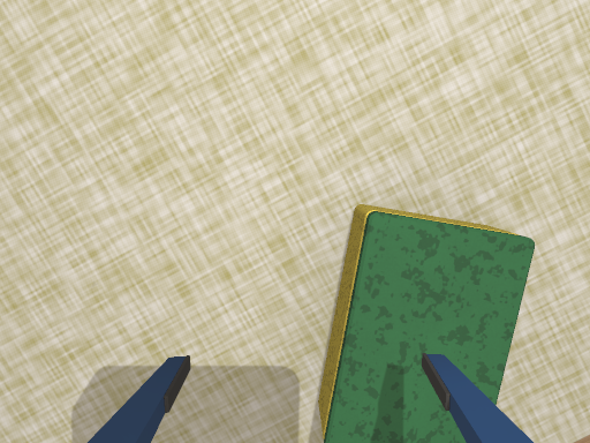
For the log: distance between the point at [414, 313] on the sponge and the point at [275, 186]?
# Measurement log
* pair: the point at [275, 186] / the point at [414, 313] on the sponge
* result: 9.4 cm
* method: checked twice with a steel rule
9.4 cm
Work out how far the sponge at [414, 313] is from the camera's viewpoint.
19.4 cm
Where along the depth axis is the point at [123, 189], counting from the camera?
22.6 cm
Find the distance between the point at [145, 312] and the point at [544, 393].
23.1 cm
